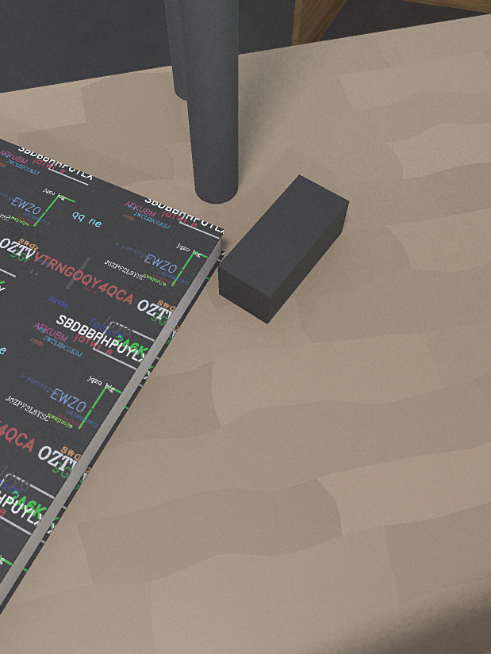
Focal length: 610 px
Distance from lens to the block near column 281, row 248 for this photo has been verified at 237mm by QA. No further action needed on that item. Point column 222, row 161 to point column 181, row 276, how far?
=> Approx. 53mm
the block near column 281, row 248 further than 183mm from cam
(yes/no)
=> Yes
